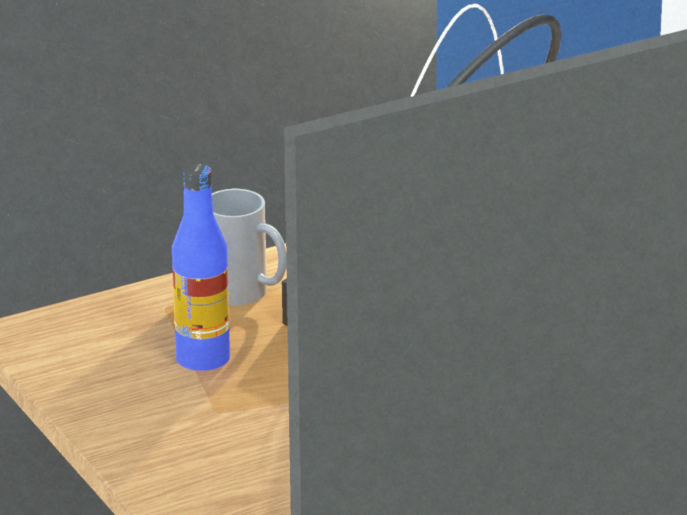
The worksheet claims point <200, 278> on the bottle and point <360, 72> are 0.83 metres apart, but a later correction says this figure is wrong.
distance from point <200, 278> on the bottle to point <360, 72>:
0.61 metres
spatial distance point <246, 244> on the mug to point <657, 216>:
0.8 metres
